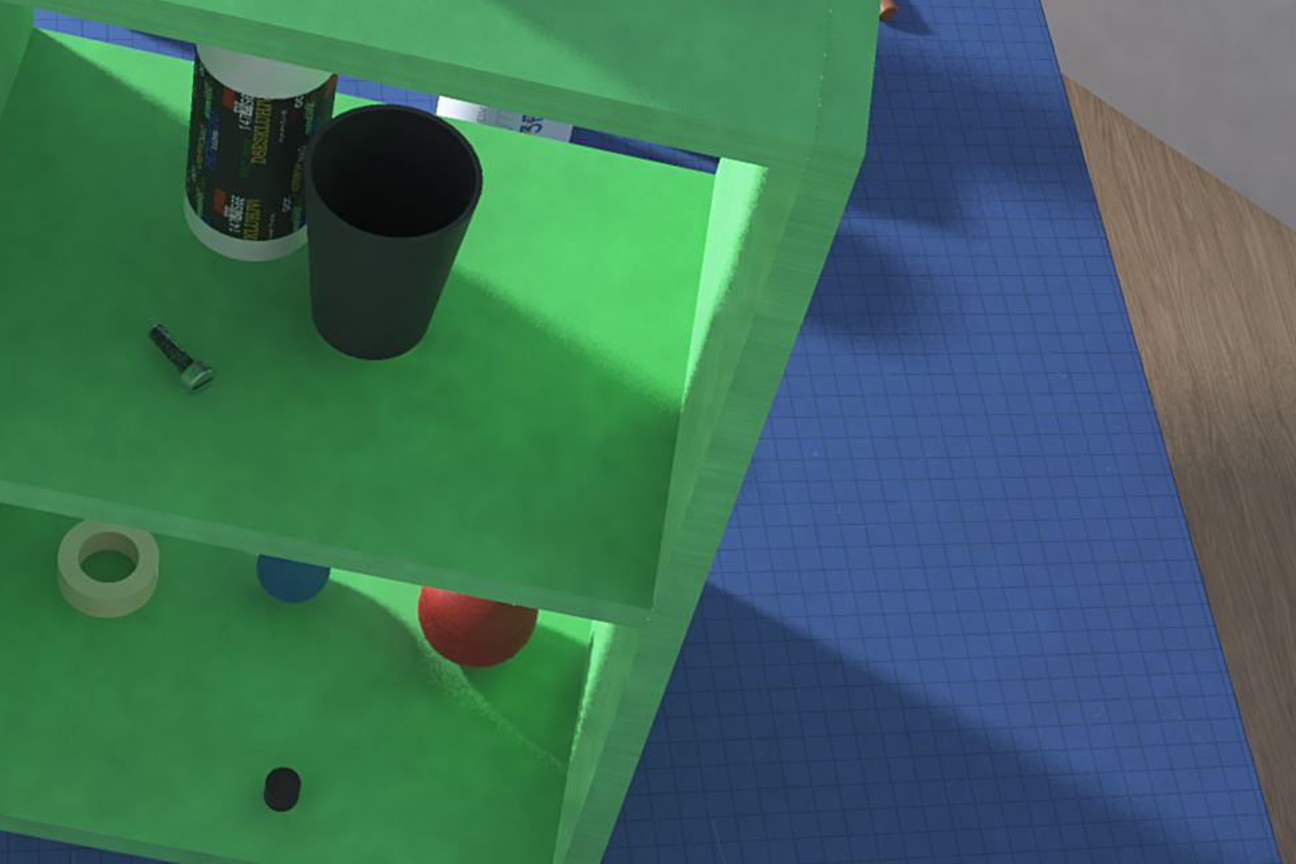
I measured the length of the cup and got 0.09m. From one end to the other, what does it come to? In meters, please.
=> 0.09m.
